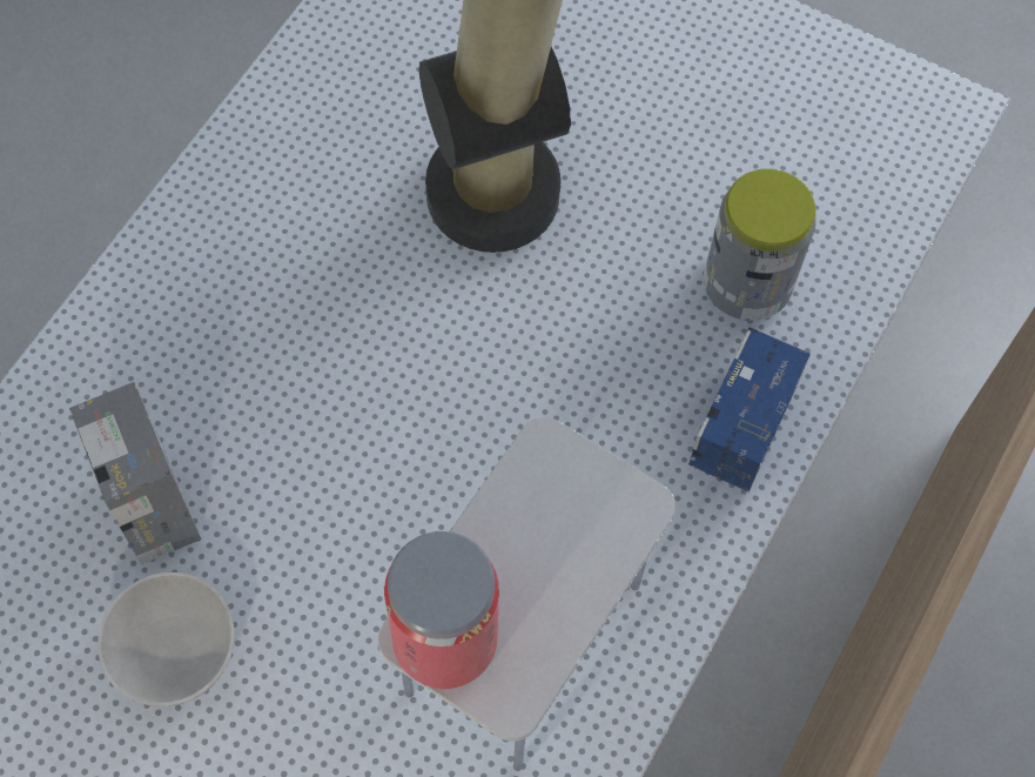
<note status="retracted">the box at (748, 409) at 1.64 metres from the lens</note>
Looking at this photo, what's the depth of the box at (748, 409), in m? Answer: about 1.54 metres
